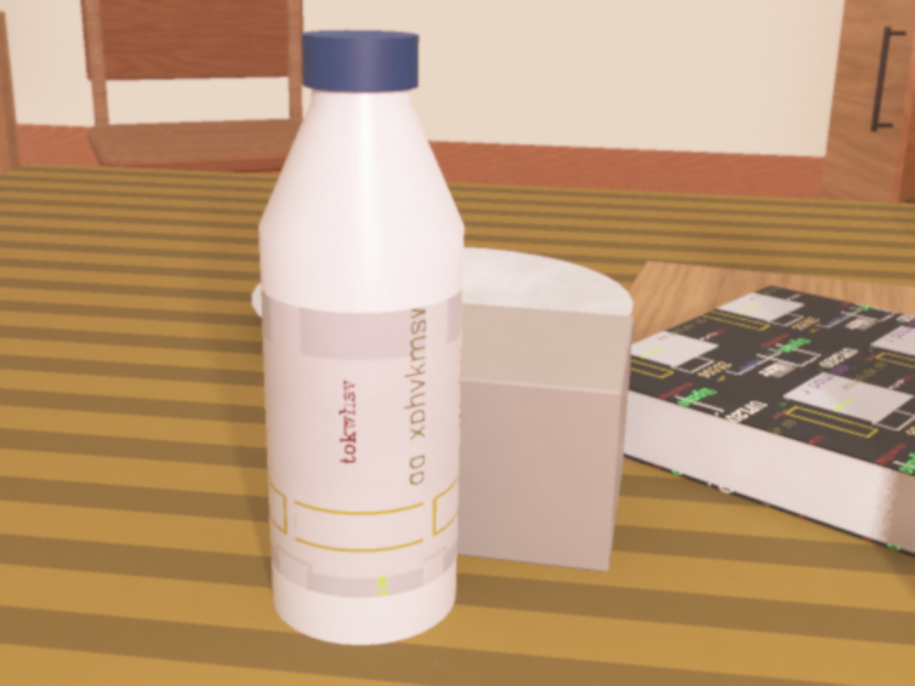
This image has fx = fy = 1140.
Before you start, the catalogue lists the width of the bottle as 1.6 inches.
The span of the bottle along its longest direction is 5 inches.
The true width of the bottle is 1.6 inches.
